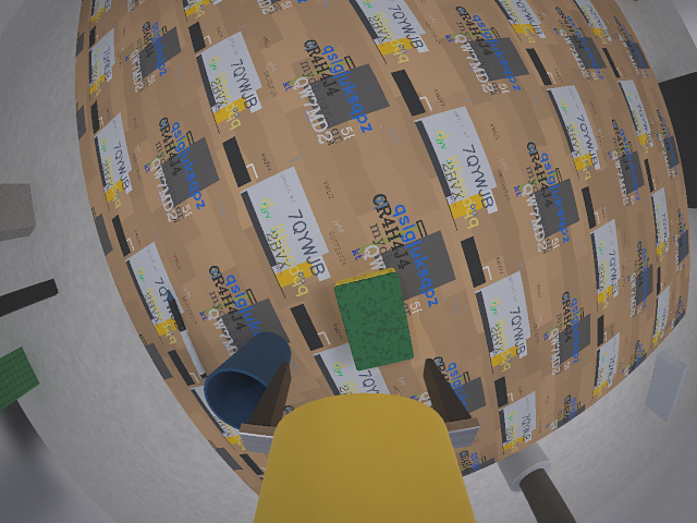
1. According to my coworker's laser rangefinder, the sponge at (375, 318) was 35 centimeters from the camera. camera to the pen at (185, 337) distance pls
Approximately 38.6 centimeters
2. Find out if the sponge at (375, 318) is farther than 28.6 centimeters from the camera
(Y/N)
Y
